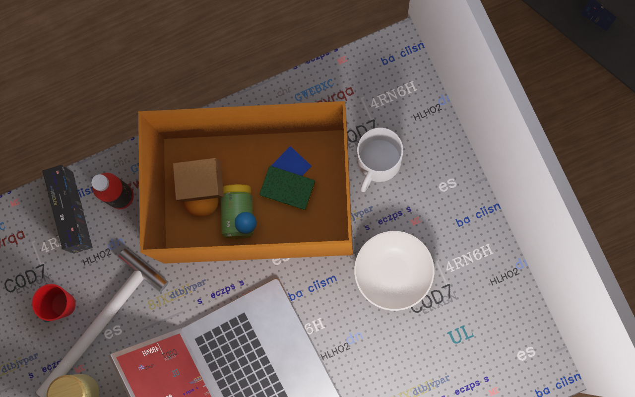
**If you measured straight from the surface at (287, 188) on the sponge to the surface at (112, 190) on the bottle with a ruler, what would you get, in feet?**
1.1

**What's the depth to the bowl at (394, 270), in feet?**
6.6

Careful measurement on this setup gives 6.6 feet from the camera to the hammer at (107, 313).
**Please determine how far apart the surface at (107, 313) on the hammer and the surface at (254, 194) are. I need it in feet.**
1.2

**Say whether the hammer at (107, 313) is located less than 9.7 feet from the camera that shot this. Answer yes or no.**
yes

